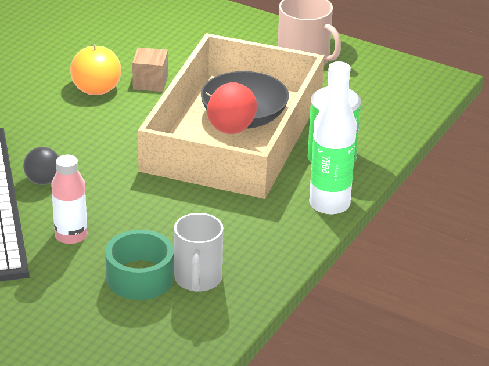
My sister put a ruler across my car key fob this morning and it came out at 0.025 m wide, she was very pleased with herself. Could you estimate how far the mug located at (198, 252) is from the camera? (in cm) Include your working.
Actual size ~ 6.5 cm
Endpoints: (174, 252), (222, 252)
Apparent size = 222 - 174 = 48 px
Focal length ~ 1510 px
Depth = focal length * actual size / apparent size = 1510 * 6.5 / 48 = 204.5 cm
